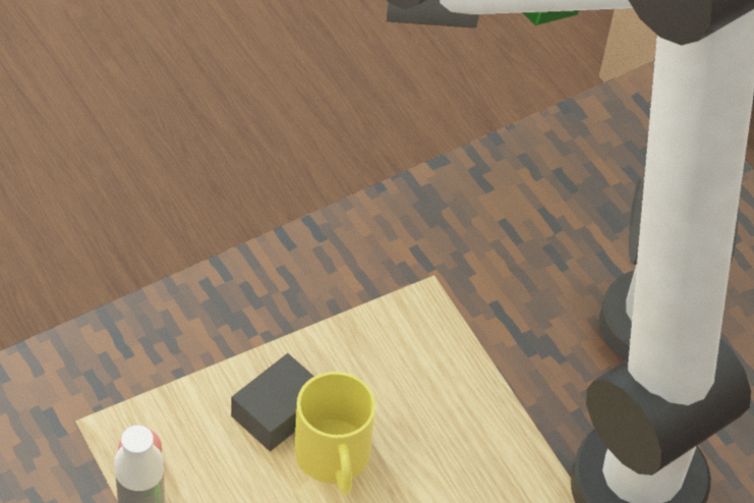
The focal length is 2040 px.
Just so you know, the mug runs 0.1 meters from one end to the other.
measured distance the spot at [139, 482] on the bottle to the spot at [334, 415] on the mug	0.2 meters
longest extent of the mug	0.1 meters
